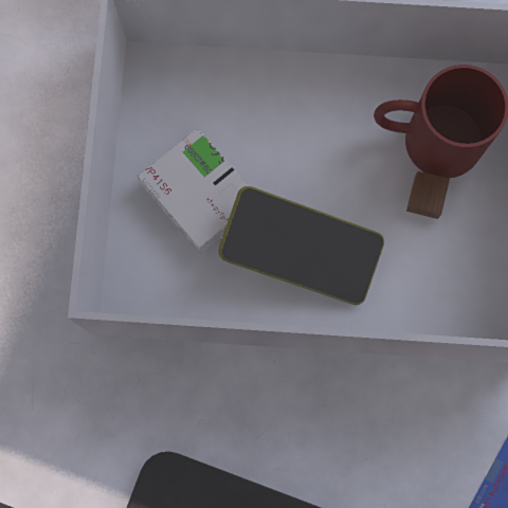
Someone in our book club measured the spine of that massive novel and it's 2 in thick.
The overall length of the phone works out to 6 in.
